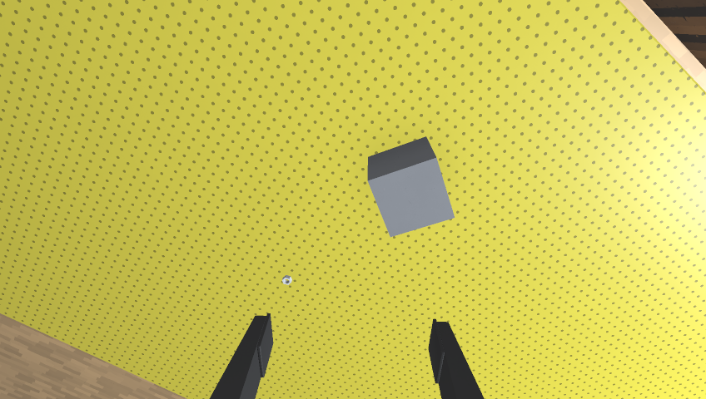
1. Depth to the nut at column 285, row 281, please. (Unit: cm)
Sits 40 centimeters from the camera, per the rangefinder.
40 cm
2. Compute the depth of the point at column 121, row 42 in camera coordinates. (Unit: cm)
about 29.8 cm
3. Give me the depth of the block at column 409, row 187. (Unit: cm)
about 28.5 cm
